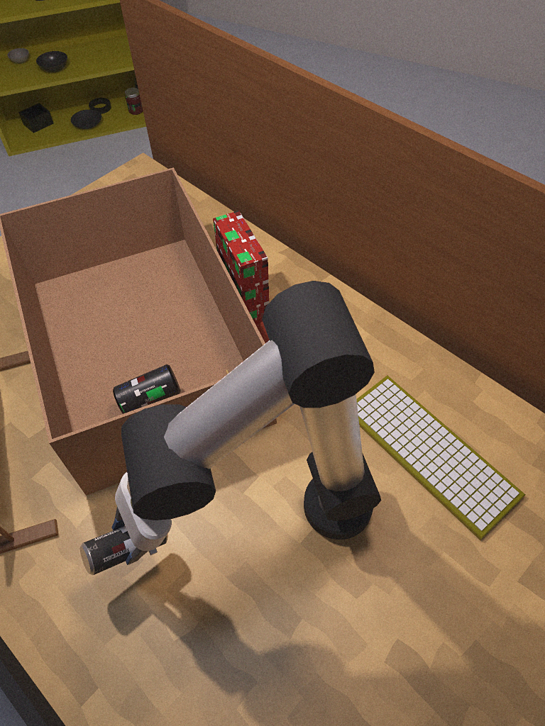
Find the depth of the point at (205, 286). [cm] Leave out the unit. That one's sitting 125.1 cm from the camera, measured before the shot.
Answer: 125.1
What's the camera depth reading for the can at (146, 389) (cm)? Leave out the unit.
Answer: 101.2
